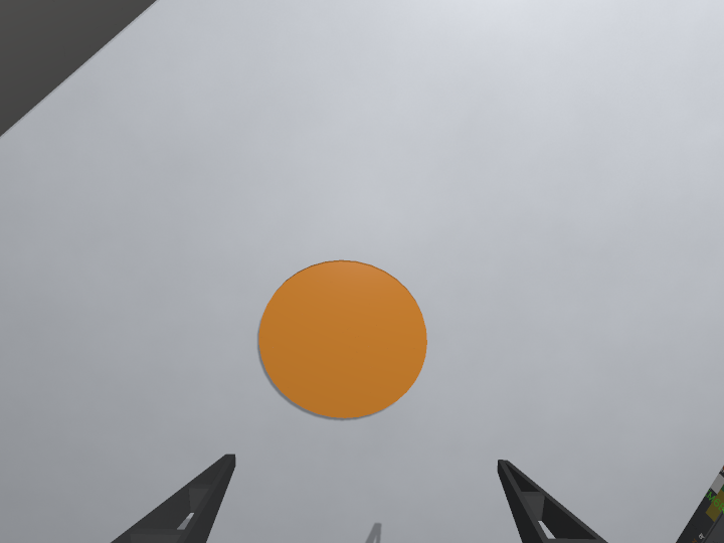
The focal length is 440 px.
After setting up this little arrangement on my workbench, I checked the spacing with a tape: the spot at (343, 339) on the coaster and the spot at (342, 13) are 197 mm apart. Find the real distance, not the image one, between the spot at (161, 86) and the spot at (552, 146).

about 237 mm

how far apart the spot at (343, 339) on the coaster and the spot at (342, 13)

197 mm

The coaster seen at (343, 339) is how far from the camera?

about 296 mm

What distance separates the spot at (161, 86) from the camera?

about 263 mm

